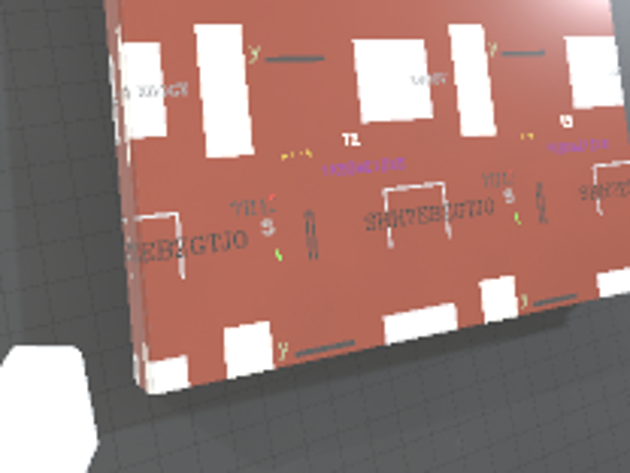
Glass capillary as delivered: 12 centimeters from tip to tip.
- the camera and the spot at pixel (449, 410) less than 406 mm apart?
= yes
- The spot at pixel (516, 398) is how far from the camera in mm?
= 276
